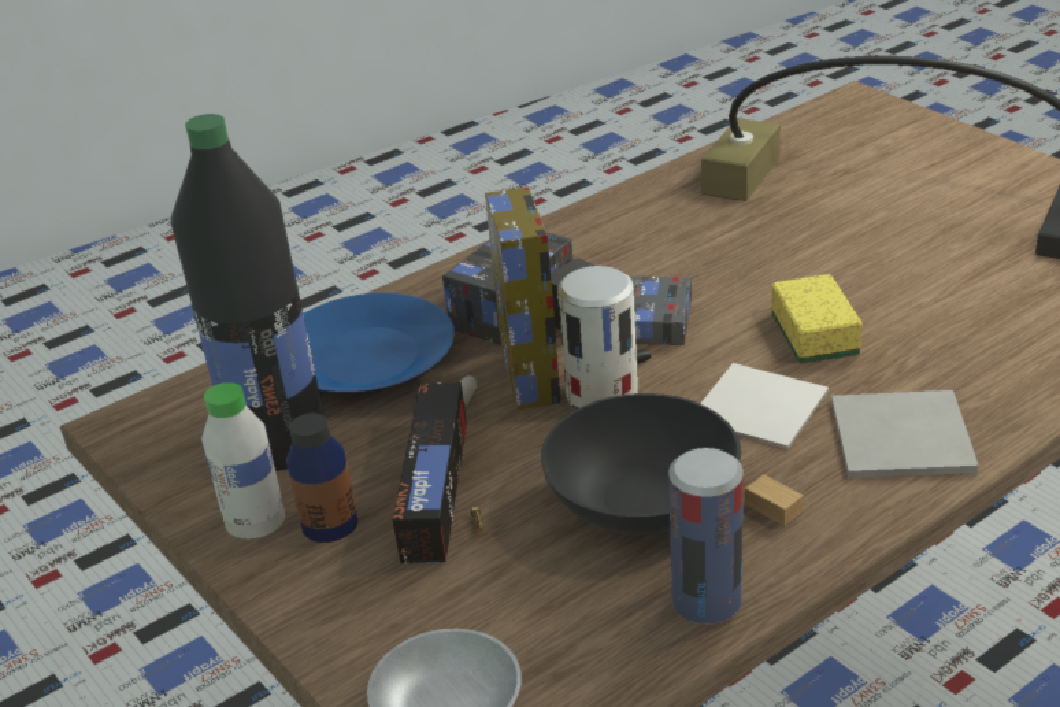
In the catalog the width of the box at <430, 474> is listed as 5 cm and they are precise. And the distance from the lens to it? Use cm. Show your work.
True span = 5.0 cm, as given
Opposite edges: (403, 468), (457, 476)
Span in pixels = √((457 − 403)² + (476 − 468)²) = 55 px
Focal length ≈ 1450 px
Distance from the camera = focal length × true span ÷ span in pixels = 1450 × 5.0 ÷ 55 = 131.8 cm
